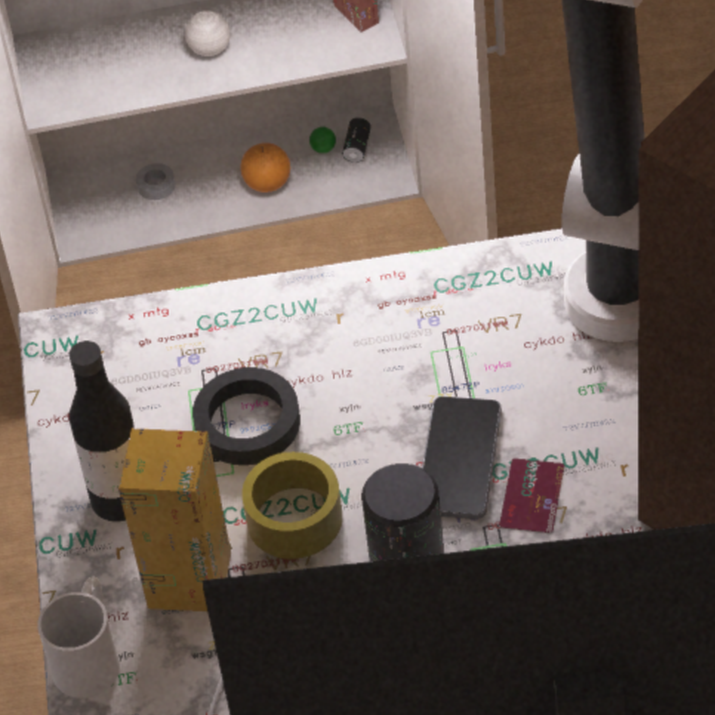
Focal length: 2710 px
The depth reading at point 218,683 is 2.6 metres.
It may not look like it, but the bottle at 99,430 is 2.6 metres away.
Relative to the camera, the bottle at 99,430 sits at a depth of 2.6 metres.
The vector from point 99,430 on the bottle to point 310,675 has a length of 0.5 metres.
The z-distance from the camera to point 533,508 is 2.7 metres.
